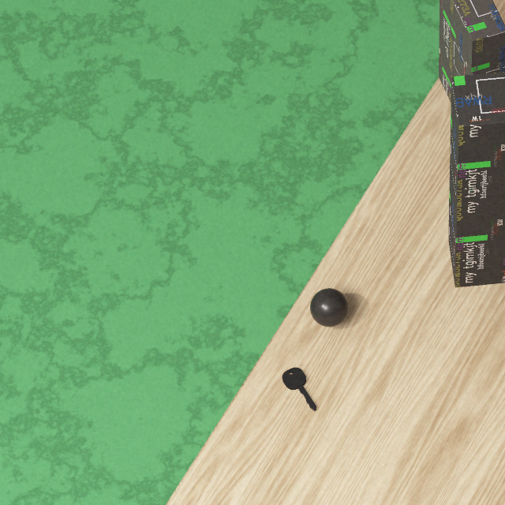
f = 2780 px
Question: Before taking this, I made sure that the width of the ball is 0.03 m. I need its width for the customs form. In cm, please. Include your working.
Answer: Actual size ≈ 3.0 cm (your figure)
So the width is 3.0 cm.
